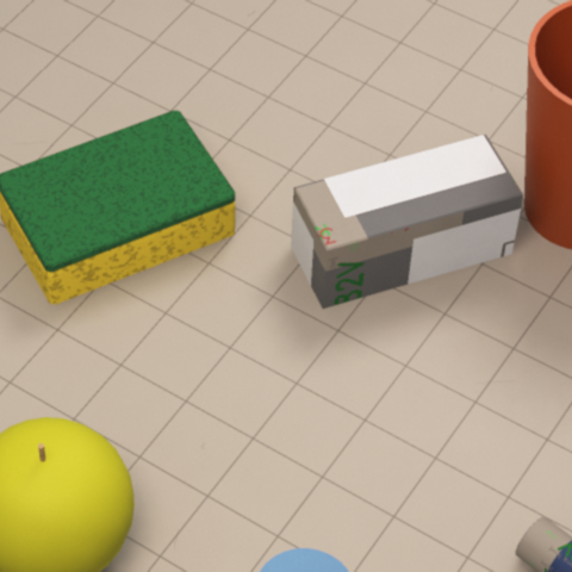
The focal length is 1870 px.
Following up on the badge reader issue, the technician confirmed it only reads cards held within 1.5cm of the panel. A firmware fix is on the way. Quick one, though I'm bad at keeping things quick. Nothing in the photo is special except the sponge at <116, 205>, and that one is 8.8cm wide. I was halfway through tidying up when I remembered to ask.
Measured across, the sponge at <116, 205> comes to 8.8cm.
